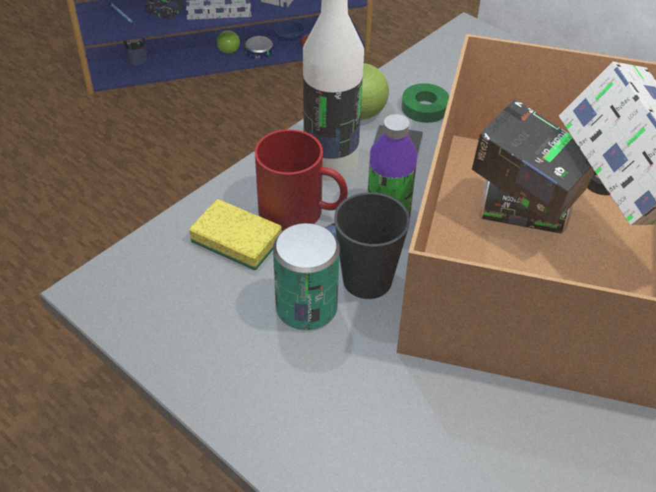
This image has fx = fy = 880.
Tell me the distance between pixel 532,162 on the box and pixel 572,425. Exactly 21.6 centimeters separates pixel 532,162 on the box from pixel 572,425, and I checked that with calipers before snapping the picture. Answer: 21.6 centimeters
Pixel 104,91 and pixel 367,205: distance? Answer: roughly 127.1 centimeters
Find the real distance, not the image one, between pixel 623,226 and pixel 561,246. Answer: roughly 6.8 centimeters
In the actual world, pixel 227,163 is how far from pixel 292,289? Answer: roughly 105.5 centimeters
